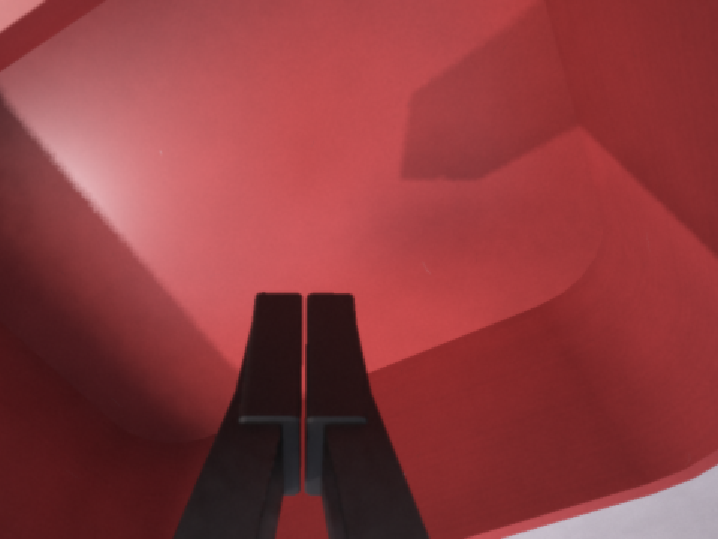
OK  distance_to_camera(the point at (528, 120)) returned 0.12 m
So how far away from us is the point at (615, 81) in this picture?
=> 0.093 m
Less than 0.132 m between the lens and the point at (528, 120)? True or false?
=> true
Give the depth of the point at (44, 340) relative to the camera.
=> 0.141 m
